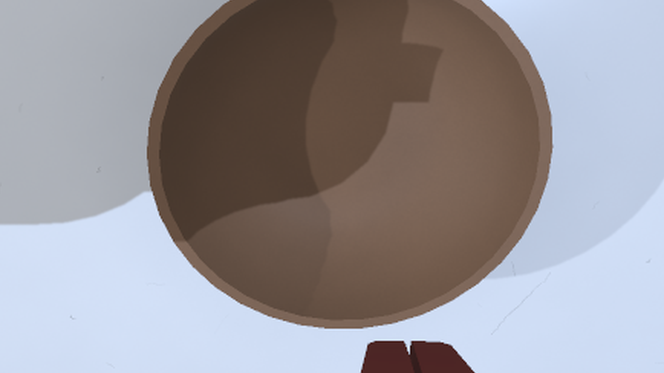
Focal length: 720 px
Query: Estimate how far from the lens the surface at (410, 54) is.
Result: Roughly 18.5 cm
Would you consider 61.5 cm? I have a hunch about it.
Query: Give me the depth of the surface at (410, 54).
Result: Roughly 18.5 cm
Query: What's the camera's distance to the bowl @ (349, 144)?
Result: Roughly 19.7 cm
